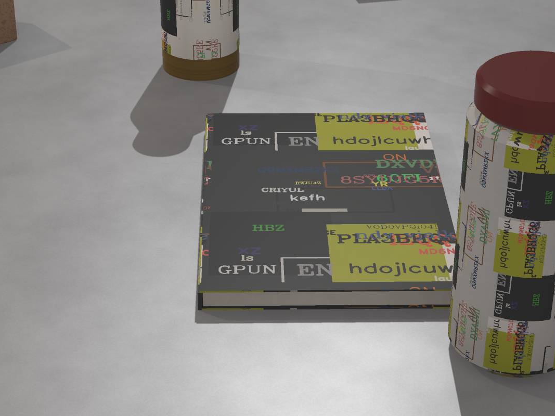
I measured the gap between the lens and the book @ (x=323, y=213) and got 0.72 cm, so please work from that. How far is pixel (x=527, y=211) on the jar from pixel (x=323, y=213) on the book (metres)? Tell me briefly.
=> About 0.174 meters apart.
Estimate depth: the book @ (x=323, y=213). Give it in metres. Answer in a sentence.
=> About 0.724 meters, going by the photo. Is 0.72 cm a typo?
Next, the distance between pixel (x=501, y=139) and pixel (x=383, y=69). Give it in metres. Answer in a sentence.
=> It's about 0.357 meters.
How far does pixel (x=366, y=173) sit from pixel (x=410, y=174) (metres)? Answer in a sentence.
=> That's roughly 0.024 meters.
